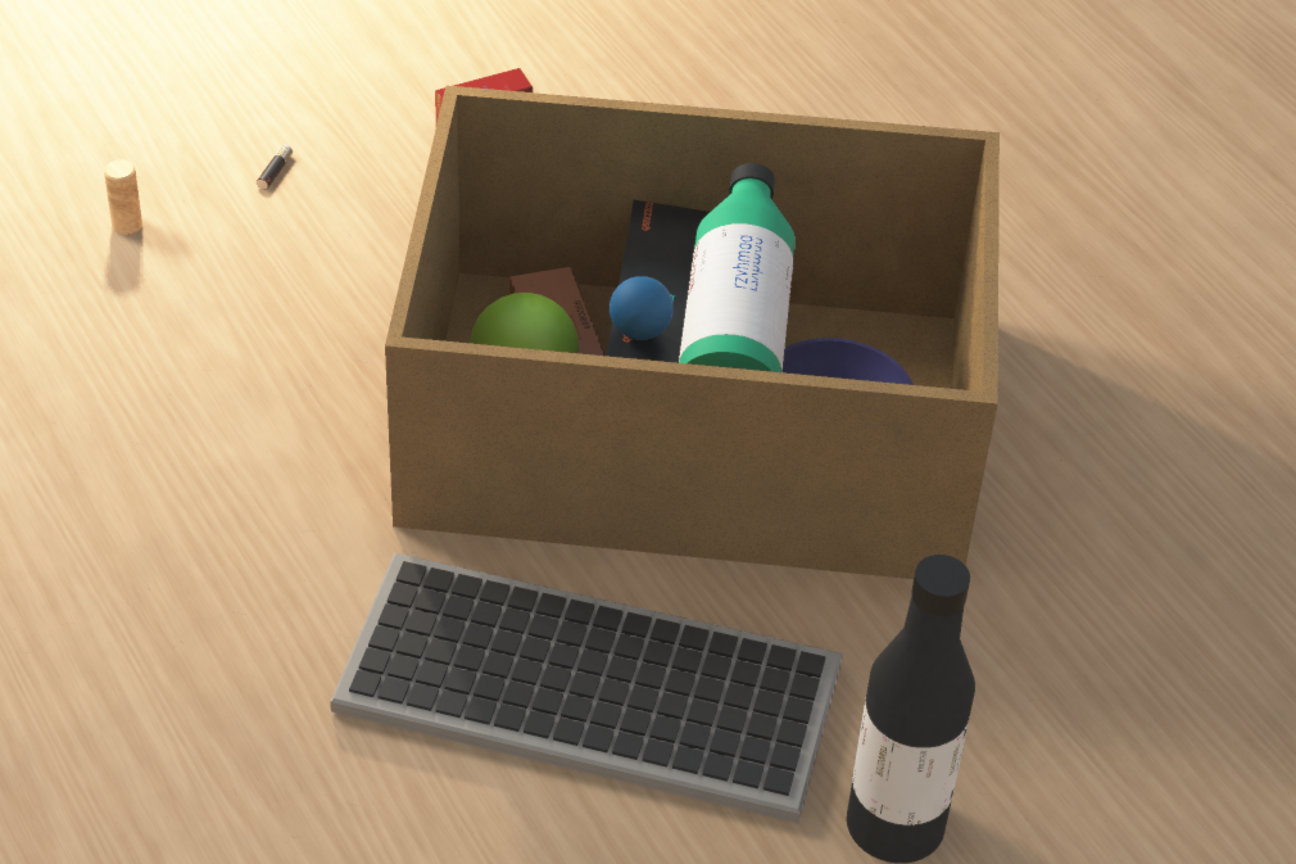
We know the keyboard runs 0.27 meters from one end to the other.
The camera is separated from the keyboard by 1.48 meters.
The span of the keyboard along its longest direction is 0.27 meters.
